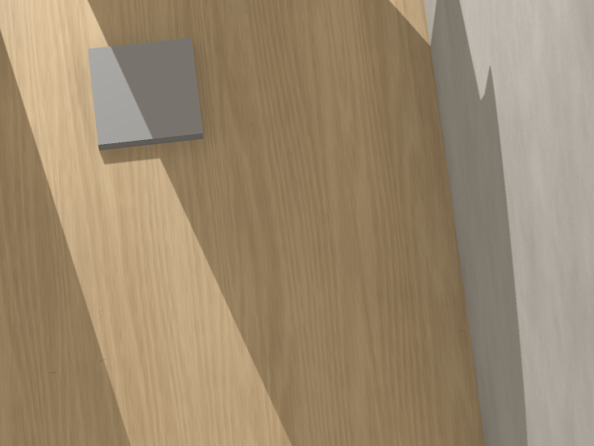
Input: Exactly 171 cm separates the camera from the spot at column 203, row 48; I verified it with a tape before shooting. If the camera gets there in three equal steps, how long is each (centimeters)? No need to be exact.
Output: 57
